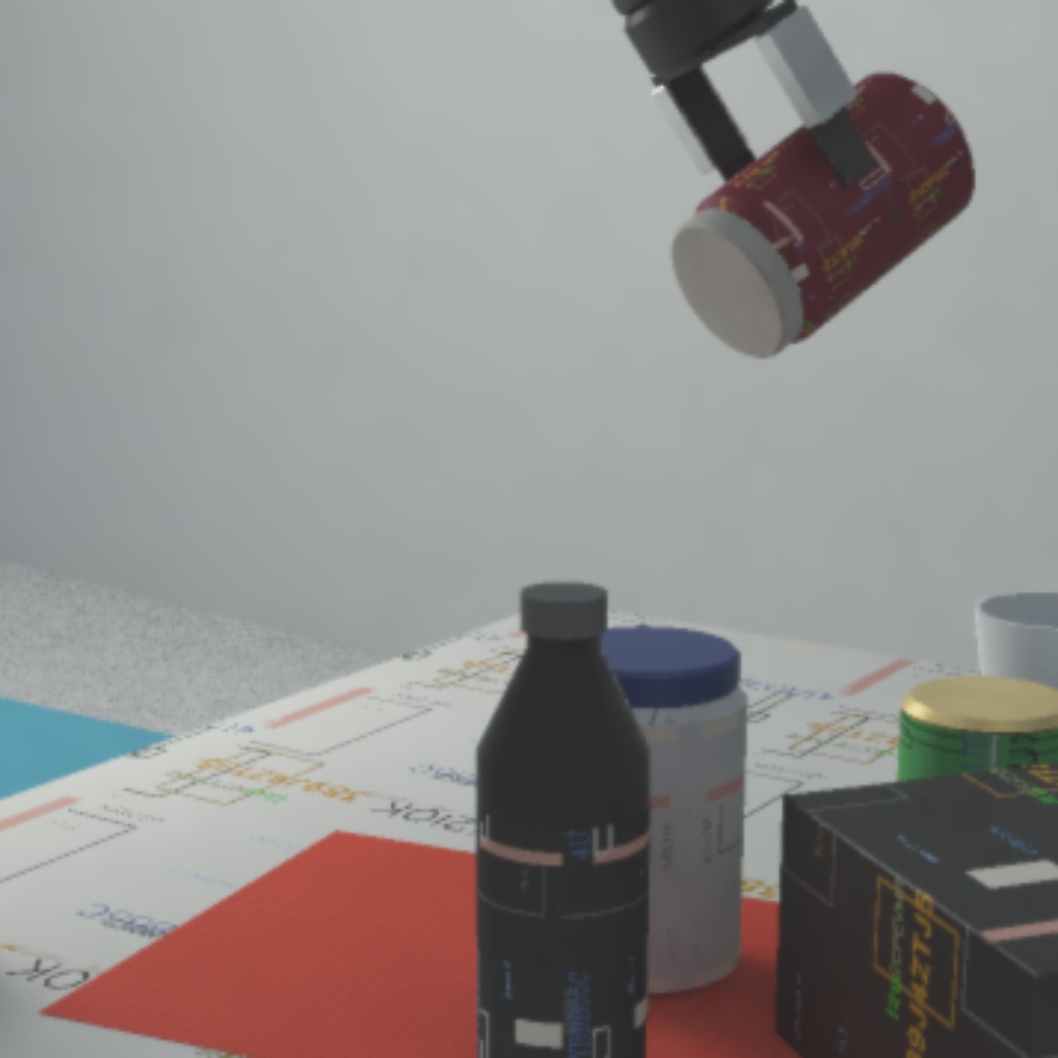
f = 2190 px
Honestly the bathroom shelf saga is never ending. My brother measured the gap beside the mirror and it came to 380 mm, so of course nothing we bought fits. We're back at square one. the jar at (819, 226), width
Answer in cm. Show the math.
Distance: about 104.5 cm
Edges: (772, 149), (877, 280)
Size in pixels = sqrt((877 - 772)^2 + (280 - 149)^2) = 168 px
True size = distance * size in pixels / focal length = 104.5 * 168 / 2190 = 8.0 cm
